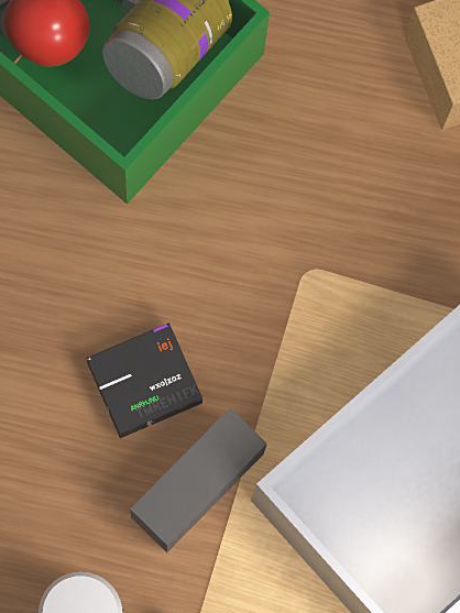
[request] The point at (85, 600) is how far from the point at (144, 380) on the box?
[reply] 0.23 m
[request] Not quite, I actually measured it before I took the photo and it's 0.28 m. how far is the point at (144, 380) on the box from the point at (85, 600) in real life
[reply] 0.28 m
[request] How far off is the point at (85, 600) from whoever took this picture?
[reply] 2.34 m
